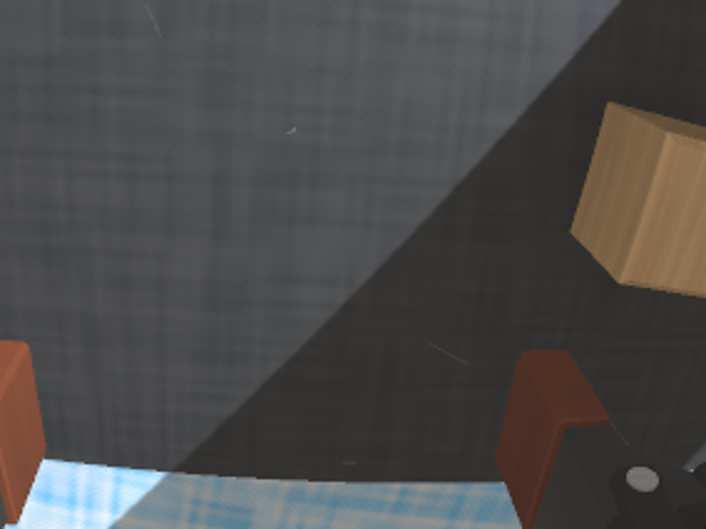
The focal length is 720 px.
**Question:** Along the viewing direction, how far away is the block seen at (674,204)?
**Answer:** around 12.4 cm

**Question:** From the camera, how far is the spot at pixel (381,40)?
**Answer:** around 13.7 cm

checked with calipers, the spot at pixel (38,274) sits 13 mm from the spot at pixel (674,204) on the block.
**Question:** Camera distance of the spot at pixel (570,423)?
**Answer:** around 10.5 cm

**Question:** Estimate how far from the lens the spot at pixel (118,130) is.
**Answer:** around 14 cm

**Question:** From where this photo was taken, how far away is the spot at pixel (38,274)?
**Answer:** around 15.1 cm

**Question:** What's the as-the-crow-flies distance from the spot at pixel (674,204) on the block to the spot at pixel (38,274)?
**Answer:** About 13.3 cm, going by the photo. Is 13 mm a typo?

